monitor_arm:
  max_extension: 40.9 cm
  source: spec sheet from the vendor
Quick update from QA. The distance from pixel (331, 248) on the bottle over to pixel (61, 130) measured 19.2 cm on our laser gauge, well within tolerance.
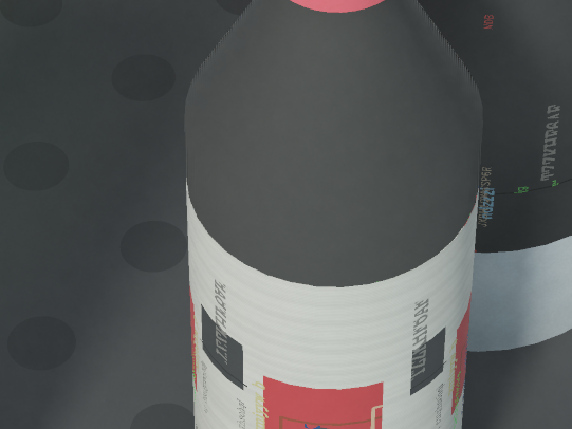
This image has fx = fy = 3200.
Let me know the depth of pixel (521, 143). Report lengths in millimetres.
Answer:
about 693 mm
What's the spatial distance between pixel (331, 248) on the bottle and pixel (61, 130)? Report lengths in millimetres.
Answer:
192 mm
